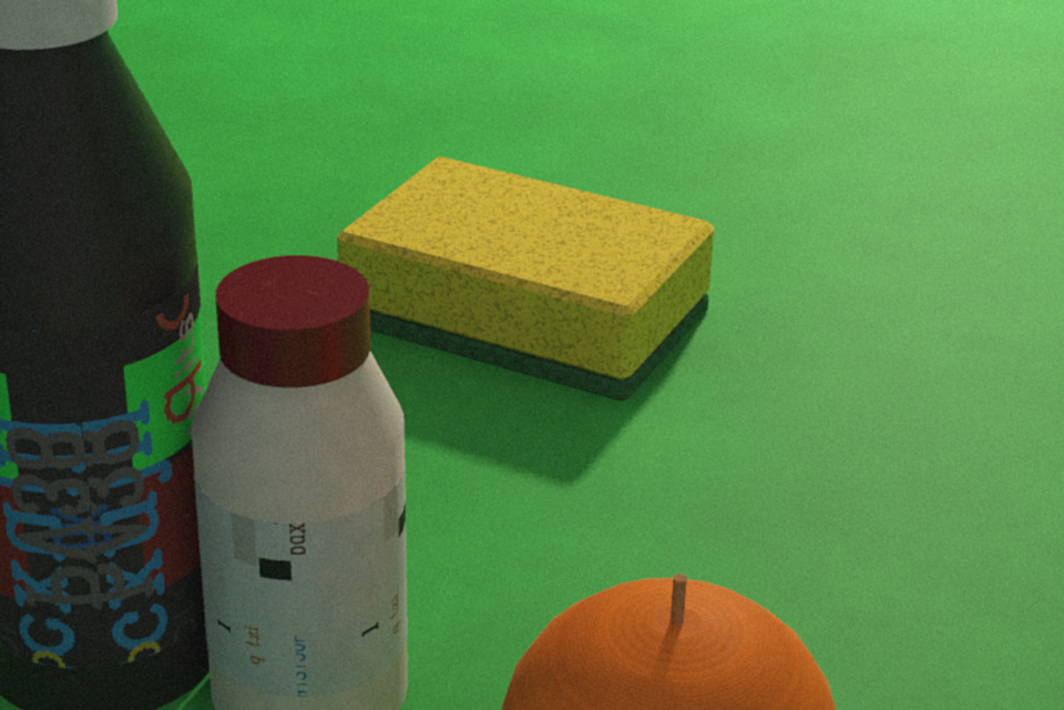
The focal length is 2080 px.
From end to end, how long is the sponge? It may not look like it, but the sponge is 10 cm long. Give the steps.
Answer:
Real size ≈ 10.0 cm, as given
No estimate is needed, so the answer is 10.0 cm.
